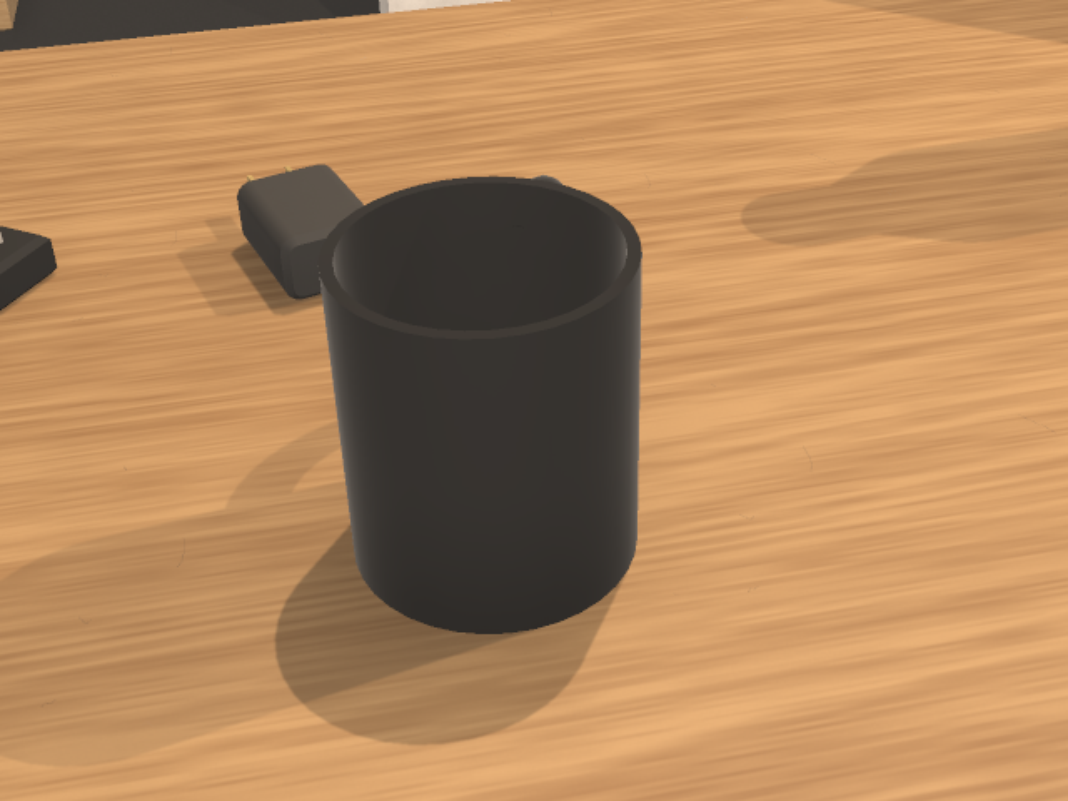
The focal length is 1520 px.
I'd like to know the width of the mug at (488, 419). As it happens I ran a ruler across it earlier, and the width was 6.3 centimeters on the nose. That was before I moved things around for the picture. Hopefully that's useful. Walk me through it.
Real span ~ 6.3 cm, as given
No estimate is needed, so the answer is 6.3 cm.
